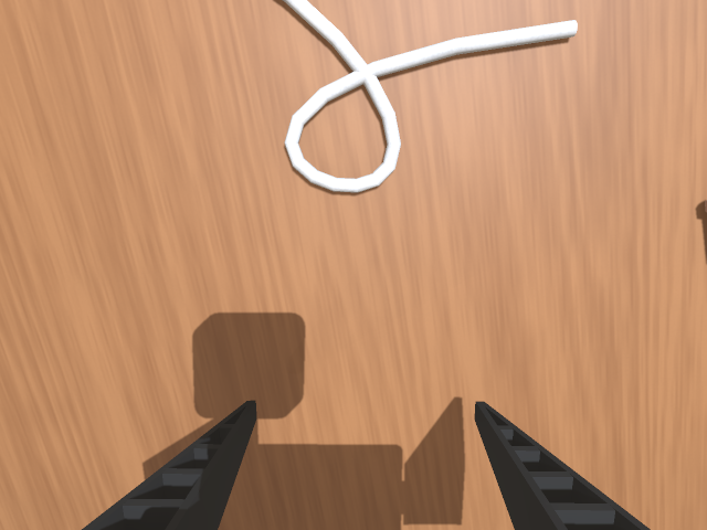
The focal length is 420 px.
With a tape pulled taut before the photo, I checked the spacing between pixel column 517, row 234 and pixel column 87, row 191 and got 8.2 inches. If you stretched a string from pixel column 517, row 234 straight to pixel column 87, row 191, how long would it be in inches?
Based on your figure, 8.2 inches.
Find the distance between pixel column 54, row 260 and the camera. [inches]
Depth: 8.3 inches.
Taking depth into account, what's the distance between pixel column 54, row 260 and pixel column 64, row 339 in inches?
I get 1.7 inches.
